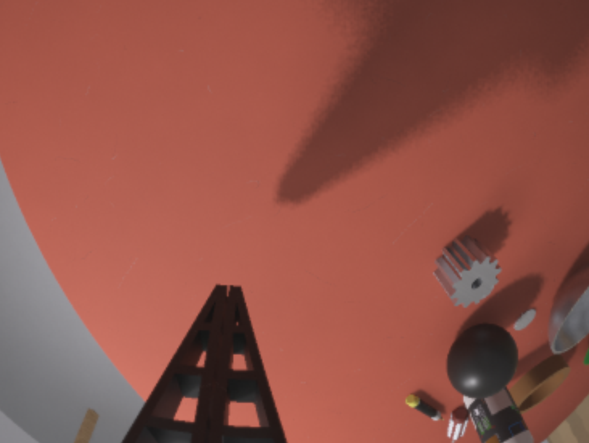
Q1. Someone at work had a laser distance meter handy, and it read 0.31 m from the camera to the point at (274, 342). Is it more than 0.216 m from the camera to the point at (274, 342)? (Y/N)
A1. Y

